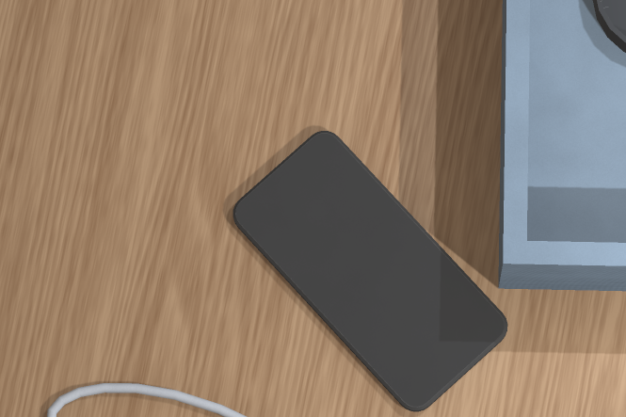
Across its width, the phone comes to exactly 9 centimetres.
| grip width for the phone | 9 centimetres |
